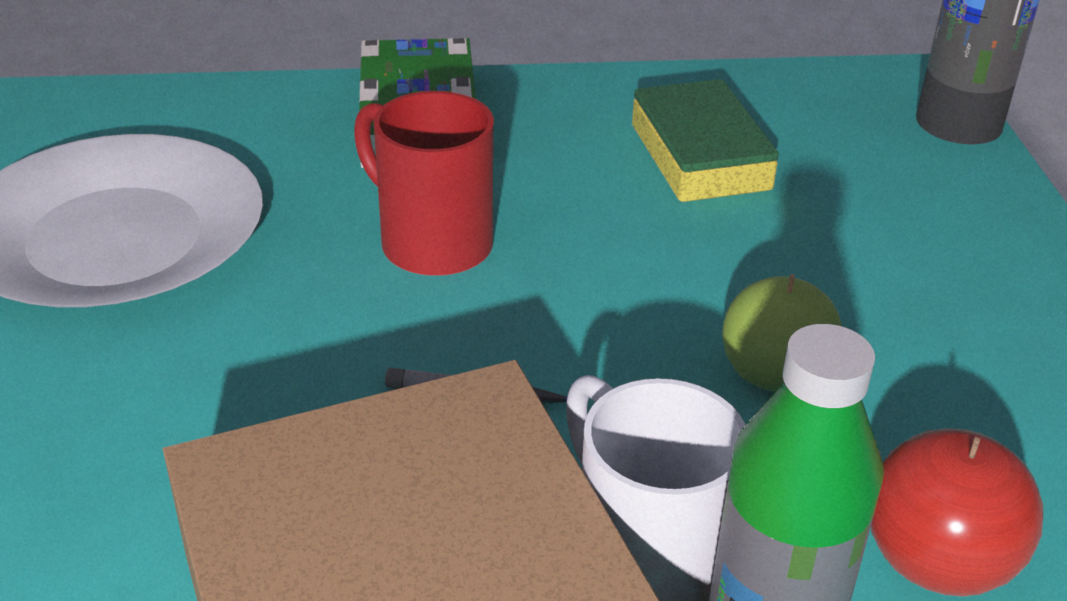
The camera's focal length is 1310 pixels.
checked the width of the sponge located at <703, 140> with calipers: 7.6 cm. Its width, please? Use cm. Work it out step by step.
True size = 7.6 cm, as given
No estimate is needed, so the answer is 7.6 cm.
